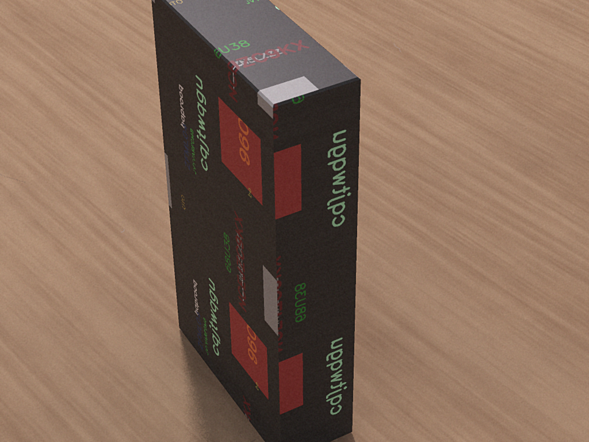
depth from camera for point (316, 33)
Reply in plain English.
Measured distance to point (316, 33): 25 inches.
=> From what you told me, 25 inches.
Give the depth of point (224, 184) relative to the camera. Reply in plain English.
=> 15.3 inches.
